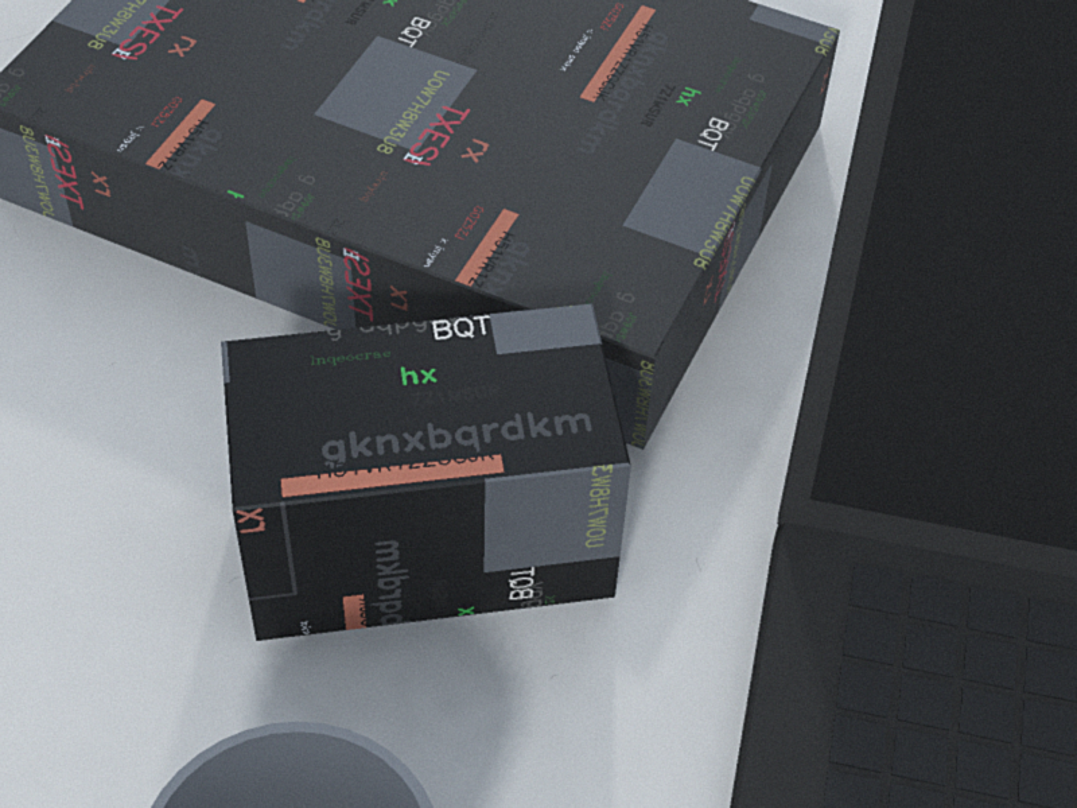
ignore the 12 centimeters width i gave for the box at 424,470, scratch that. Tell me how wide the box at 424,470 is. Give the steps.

Distance from the camera ≈ 52.9 cm
Edge pixels: (232, 492), (626, 450)
Size in the image = √((626 - 232)² + (492 - 450)²) = 396 px
Focal length ≈ 1790 px
Real size = distance from the camera × size in the image / focal length = 52.9 × 396 / 1790 = 11.7 cm
